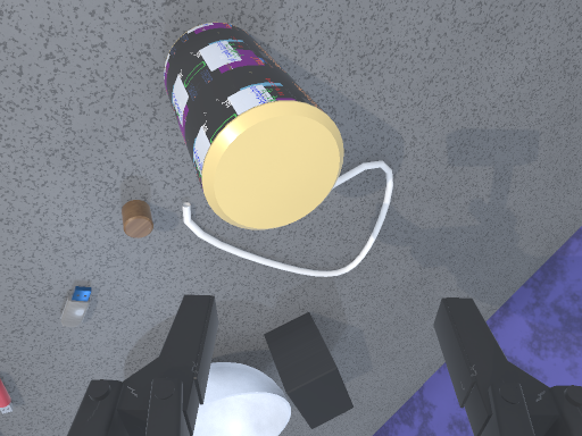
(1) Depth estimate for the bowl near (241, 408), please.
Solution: Looks like 51.4 cm.
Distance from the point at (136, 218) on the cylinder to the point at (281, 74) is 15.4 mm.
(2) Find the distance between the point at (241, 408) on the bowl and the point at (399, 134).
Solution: Roughly 37.8 cm.
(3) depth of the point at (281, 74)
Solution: The camera is 19.3 cm from the point at (281, 74).
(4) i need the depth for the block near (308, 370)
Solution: The camera is 42.5 cm from the block near (308, 370).
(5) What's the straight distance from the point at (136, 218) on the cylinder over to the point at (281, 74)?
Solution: That 15.4 mm doesn't fit this picture. I'd estimate 15.4 cm.
